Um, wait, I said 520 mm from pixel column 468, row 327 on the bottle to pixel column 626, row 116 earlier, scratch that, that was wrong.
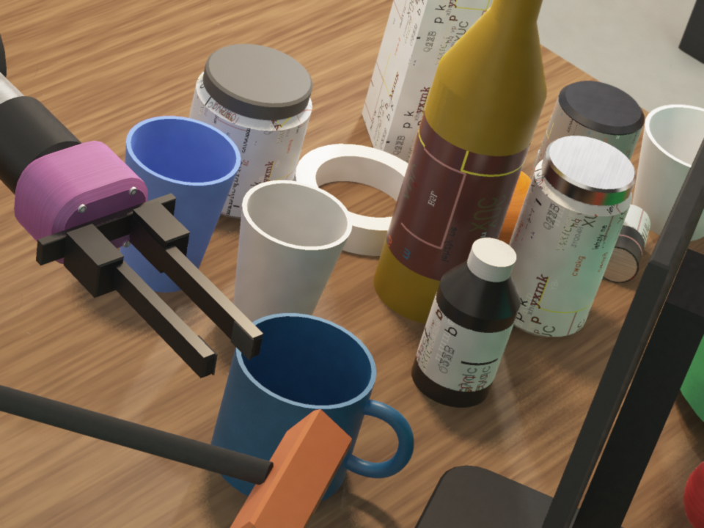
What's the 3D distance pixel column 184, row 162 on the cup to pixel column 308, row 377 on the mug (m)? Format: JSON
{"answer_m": 0.19}
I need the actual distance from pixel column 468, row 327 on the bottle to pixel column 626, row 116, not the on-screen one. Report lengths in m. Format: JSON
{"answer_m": 0.25}
